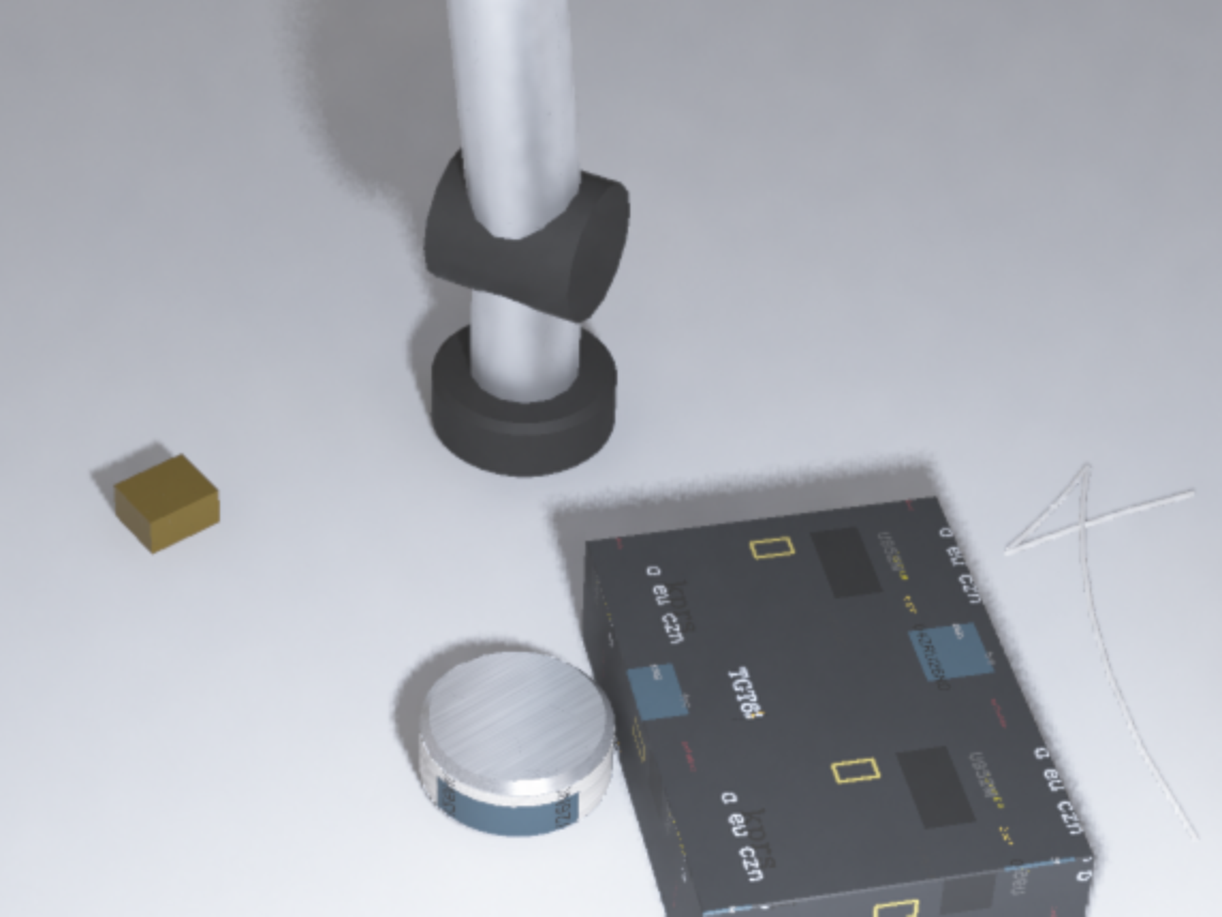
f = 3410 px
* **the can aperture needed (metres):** 0.08
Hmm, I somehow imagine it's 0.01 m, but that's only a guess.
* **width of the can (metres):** 0.08
